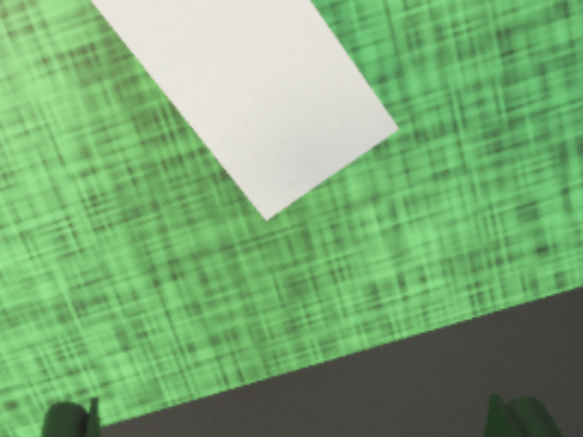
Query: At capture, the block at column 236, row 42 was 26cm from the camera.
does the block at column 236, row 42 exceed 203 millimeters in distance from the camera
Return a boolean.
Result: True
